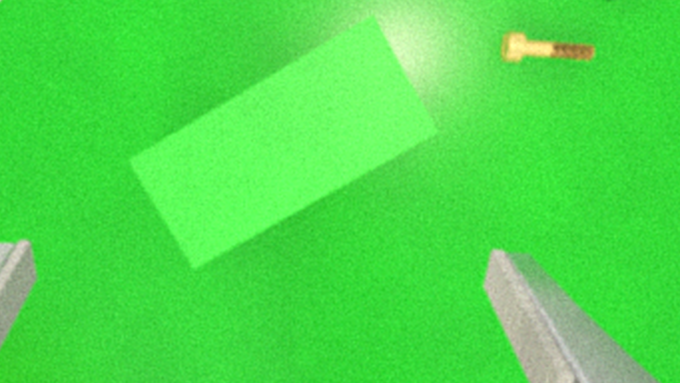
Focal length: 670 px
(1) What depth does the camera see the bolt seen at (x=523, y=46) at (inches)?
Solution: 13.6
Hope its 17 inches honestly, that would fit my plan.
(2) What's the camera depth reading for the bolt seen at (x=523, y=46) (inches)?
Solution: 13.6
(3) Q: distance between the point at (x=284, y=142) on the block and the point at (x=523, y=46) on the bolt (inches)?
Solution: 5.2
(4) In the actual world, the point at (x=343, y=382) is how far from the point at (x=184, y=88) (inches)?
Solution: 7.4
